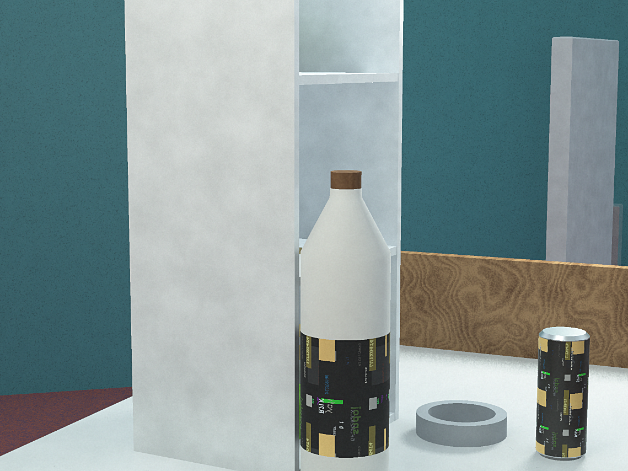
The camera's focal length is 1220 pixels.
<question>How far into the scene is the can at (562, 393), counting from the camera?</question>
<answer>127.4 centimeters</answer>
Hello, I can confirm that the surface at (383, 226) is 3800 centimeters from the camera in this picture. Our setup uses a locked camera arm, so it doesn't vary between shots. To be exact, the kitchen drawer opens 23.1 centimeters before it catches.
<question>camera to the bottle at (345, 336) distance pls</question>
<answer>115.5 centimeters</answer>
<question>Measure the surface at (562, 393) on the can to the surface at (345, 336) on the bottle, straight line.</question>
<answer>26.7 centimeters</answer>
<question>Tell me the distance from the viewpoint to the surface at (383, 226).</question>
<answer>It looks closer to 140.6 centimeters, so I'd double-check that 3800 centimeters.</answer>
